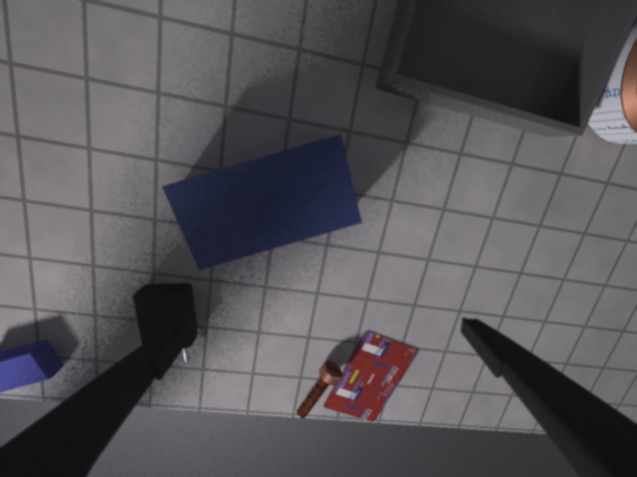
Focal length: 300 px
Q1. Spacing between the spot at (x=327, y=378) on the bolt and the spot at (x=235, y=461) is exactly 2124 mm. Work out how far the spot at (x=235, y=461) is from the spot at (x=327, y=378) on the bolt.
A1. It comes to 2124 mm.

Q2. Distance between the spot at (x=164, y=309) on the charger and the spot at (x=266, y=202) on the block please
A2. Straight line: 140 mm.

